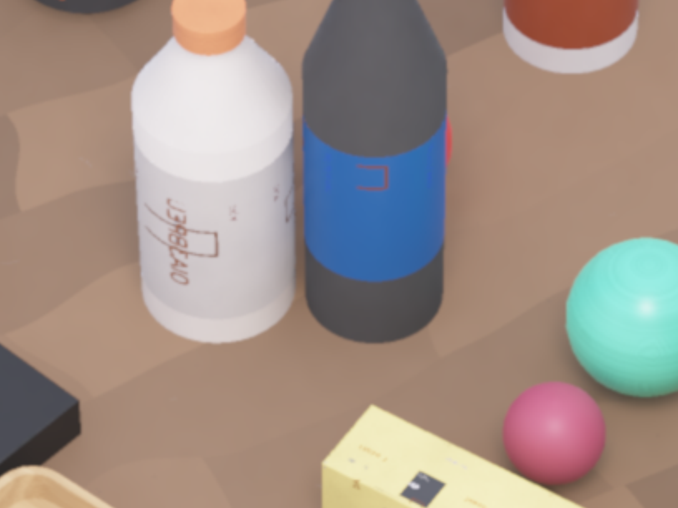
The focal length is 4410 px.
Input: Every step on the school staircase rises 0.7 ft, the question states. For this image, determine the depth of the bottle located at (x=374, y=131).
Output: Around 5.9 ft
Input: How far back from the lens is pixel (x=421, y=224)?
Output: Around 6.1 ft
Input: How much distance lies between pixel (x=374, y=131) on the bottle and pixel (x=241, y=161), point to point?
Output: Around 0.2 ft
